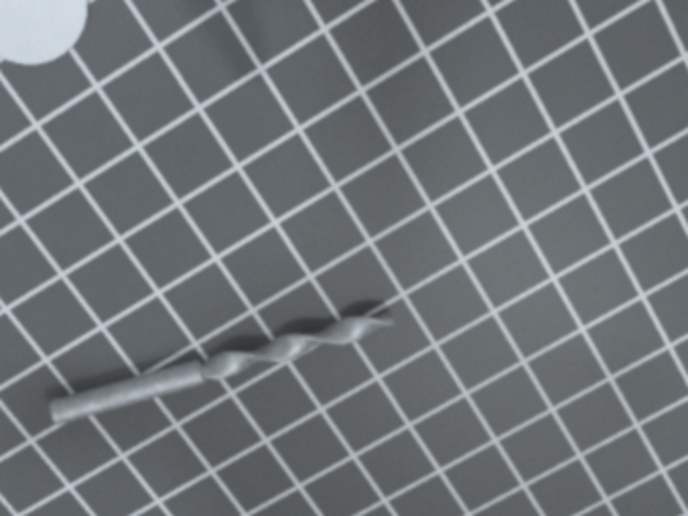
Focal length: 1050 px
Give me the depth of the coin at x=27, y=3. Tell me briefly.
It's about 18.9 cm away.
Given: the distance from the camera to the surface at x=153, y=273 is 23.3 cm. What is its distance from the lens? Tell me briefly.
Using the given value, 23.3 cm.
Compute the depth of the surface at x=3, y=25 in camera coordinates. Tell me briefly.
Depth: 20.6 cm.
